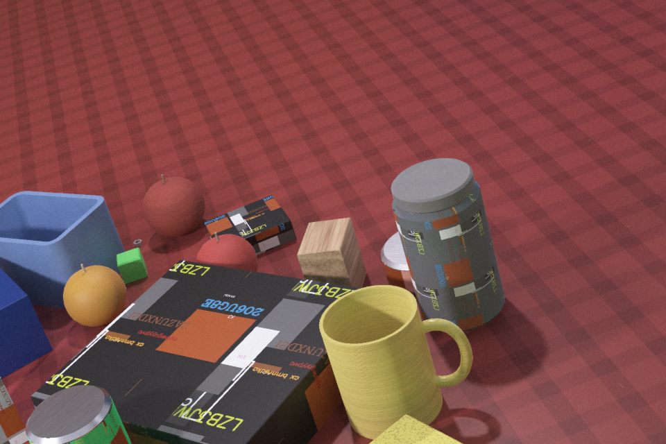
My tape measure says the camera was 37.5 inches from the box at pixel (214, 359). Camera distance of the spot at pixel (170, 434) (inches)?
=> 34.9 inches.
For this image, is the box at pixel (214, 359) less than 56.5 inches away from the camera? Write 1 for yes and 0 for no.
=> 1
